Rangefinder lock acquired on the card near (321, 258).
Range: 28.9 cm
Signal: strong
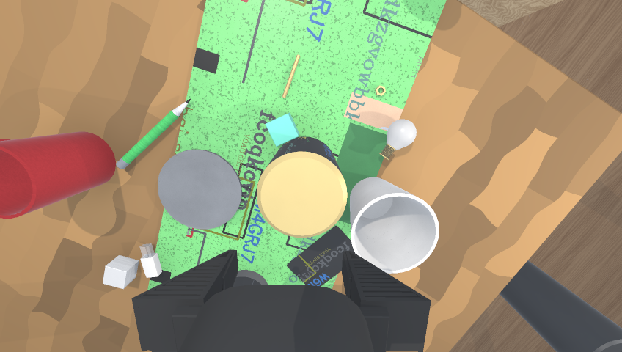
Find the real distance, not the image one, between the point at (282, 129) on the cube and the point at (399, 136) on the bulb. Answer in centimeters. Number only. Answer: 9.9
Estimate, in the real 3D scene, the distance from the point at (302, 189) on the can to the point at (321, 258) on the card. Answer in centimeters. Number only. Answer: 13.6
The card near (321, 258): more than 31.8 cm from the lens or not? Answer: no
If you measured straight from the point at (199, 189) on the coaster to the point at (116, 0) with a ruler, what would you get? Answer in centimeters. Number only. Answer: 17.2
